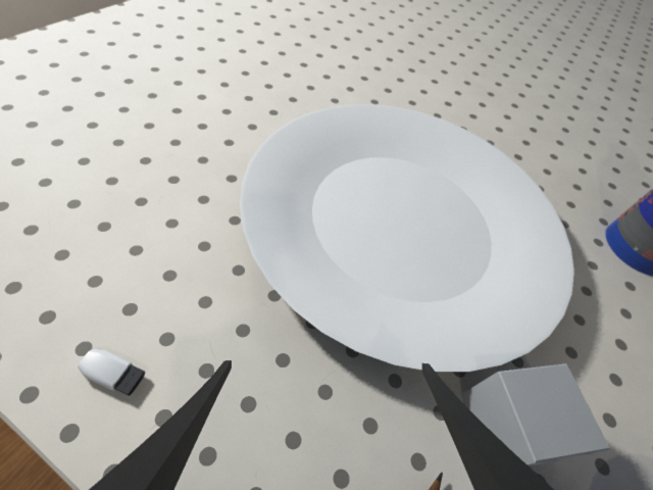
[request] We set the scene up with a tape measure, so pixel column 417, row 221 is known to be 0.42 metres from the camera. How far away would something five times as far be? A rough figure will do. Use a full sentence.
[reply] Going by the figure you gave, it's 2.1 metres.
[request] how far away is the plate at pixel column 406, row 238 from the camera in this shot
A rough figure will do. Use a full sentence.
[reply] The depth of the plate at pixel column 406, row 238 is 0.4 metres.
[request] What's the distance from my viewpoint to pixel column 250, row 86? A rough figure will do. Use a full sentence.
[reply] Measured from the camera, pixel column 250, row 86 is 0.53 metres away.
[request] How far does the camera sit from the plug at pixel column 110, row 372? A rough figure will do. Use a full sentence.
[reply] The plug at pixel column 110, row 372 has a depth from the camera of 0.28 metres.
